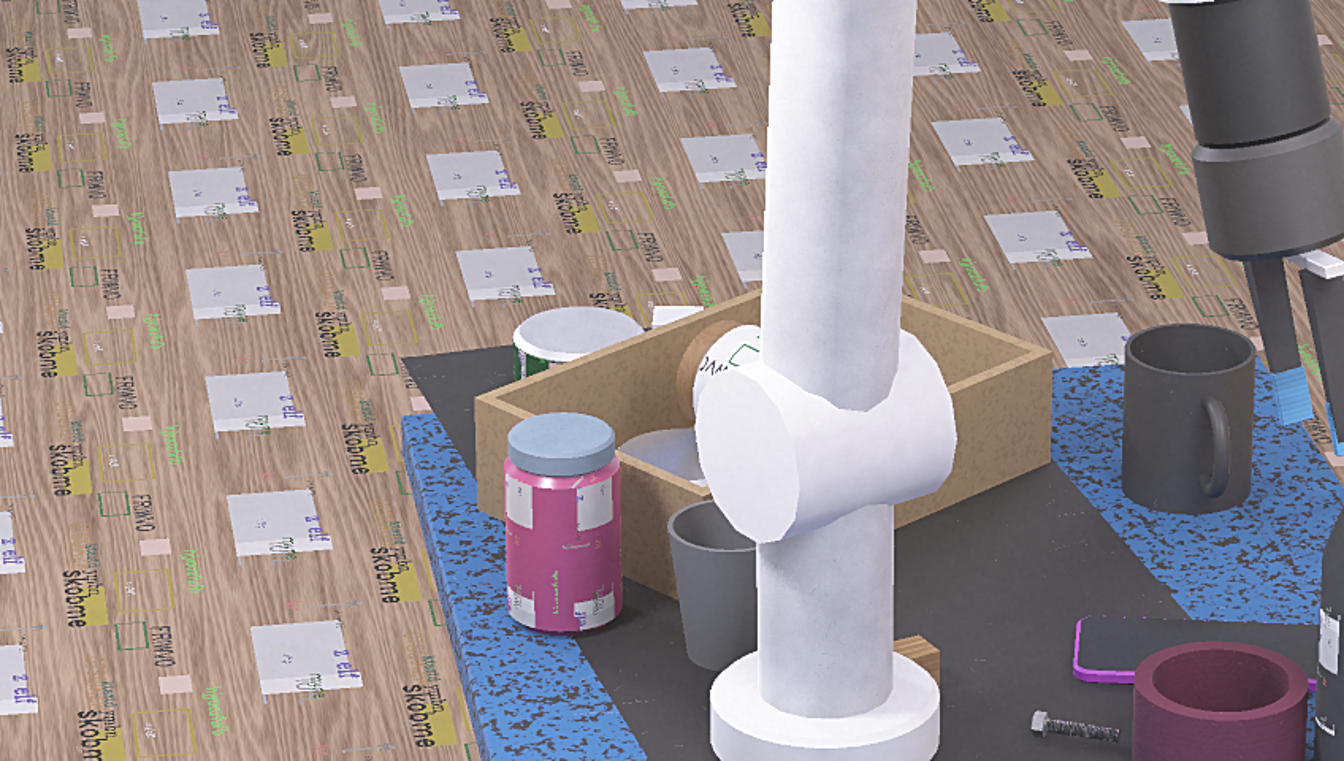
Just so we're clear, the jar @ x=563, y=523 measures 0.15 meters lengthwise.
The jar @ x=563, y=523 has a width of 0.08 meters.
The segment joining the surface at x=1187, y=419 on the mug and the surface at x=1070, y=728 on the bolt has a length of 0.37 meters.
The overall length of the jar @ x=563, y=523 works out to 0.15 meters.
